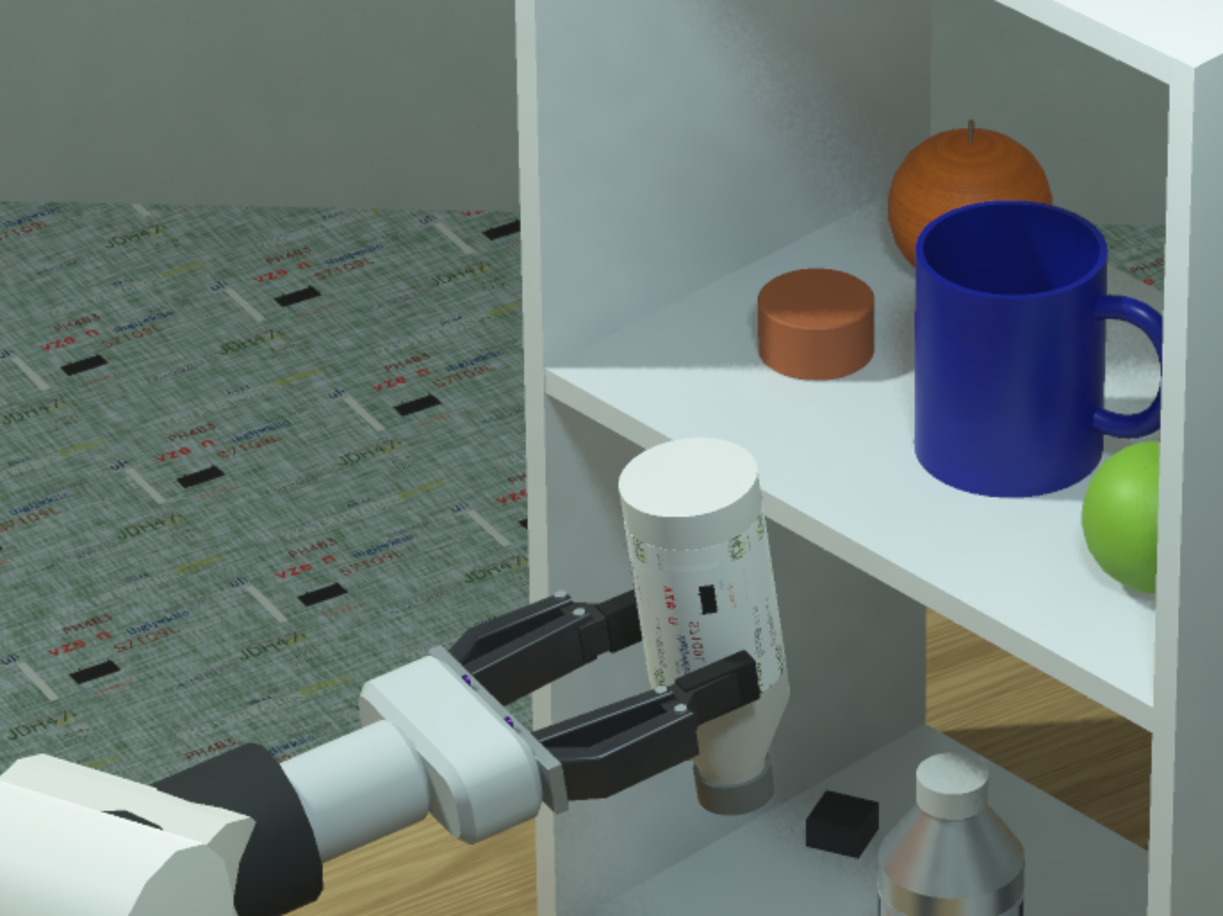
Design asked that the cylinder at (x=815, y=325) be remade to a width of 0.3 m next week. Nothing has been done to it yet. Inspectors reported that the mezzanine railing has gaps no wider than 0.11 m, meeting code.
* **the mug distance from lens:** 2.98 m
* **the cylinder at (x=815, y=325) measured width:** 0.05 m
